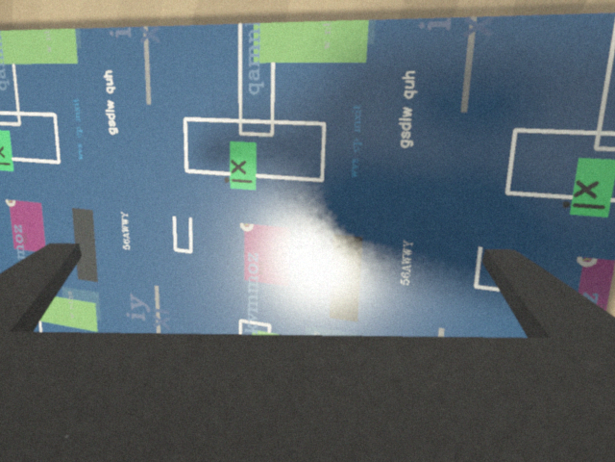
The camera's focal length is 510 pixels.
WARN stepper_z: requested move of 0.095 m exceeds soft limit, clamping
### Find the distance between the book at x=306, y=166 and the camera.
Depth: 0.169 m.

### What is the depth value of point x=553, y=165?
It's roughly 0.148 m from the lens.

